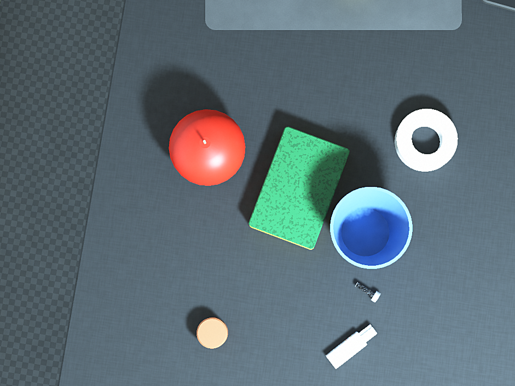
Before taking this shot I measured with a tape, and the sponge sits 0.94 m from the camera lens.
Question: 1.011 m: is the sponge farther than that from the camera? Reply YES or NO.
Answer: NO

